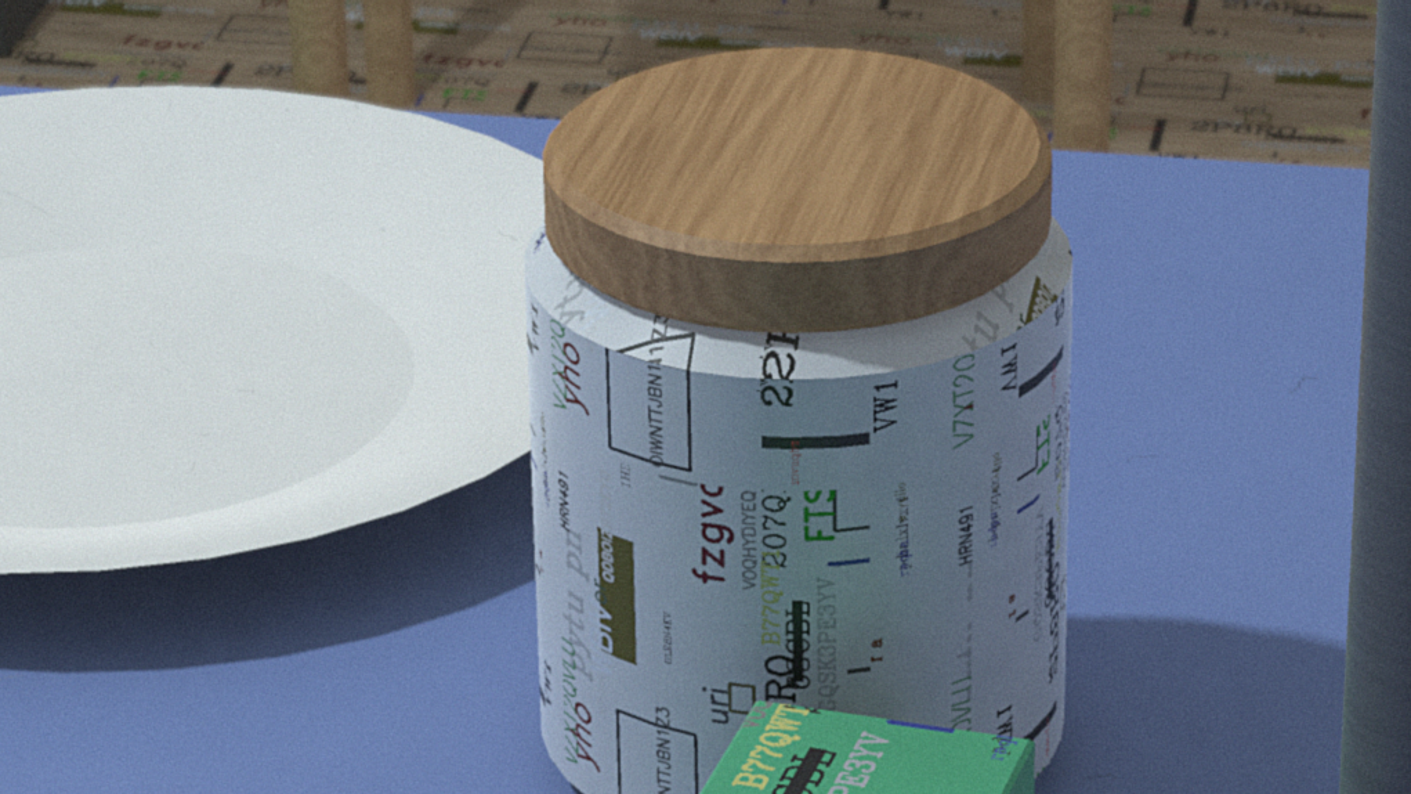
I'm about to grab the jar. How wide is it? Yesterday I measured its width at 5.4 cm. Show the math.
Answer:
Physical size = 5.4 cm (your figure)
Answer: 5.4 cm
